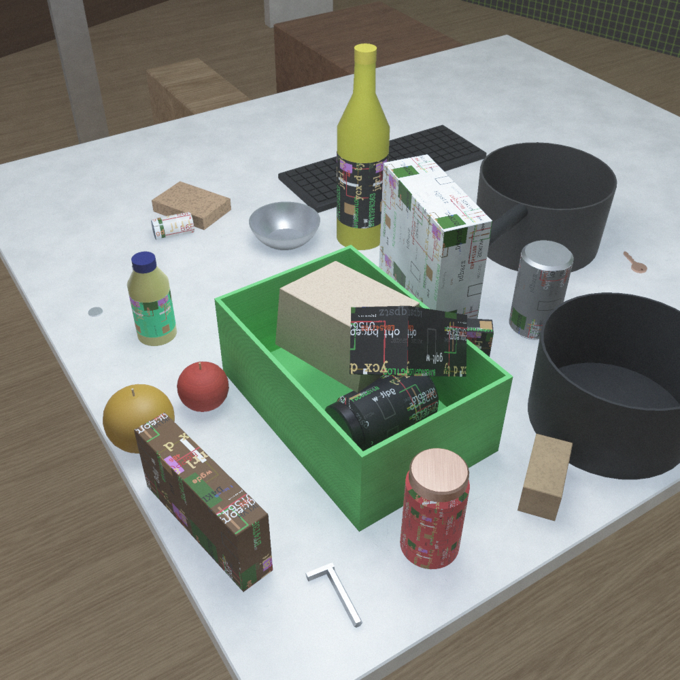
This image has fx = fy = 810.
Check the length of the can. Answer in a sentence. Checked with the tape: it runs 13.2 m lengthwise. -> That 13.2 m doesn't fit this picture. I'd estimate 13.2 centimeters.
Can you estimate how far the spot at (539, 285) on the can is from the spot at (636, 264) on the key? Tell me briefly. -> Straight line: 27.3 centimeters.
